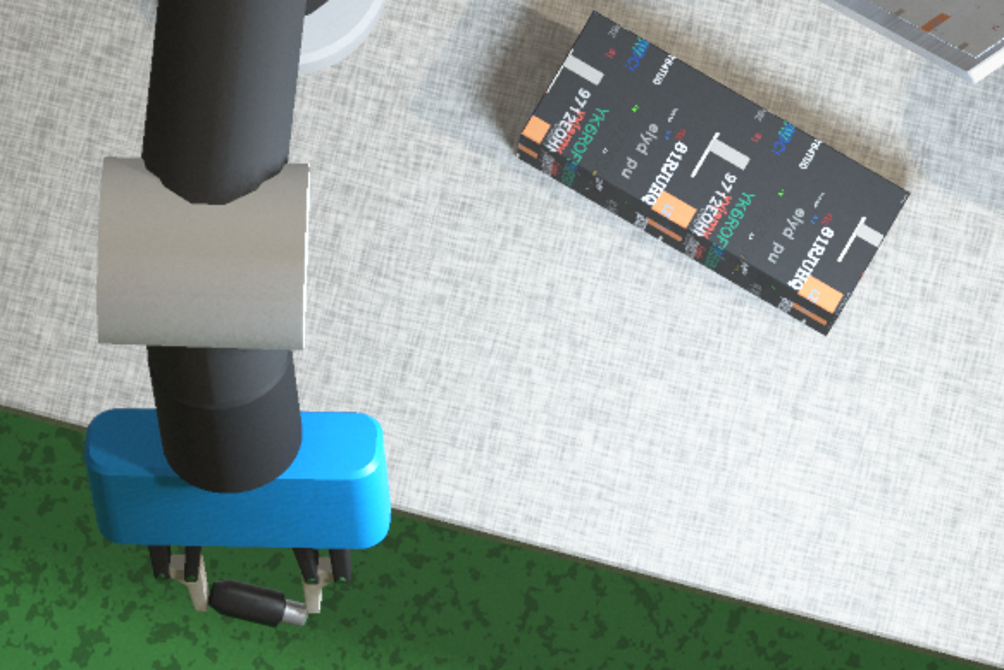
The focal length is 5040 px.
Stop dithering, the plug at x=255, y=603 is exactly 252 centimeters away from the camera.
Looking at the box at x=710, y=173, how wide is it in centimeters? 9
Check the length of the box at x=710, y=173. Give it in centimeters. 19
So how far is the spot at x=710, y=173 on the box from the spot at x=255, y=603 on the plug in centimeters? 33
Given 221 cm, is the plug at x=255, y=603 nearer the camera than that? no
